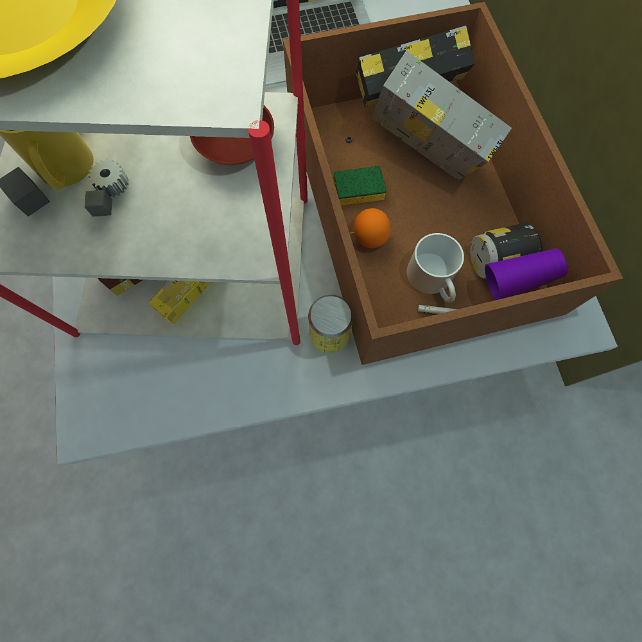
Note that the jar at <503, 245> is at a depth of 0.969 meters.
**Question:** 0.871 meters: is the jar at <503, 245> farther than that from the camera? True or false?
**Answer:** True.

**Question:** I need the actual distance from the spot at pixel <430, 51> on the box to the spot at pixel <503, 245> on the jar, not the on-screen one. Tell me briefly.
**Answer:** 0.472 meters

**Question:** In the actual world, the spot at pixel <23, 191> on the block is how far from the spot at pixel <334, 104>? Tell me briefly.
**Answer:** Straight line: 0.817 meters.

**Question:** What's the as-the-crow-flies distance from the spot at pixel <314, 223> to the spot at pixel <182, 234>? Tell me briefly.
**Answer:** Straight line: 0.452 meters.

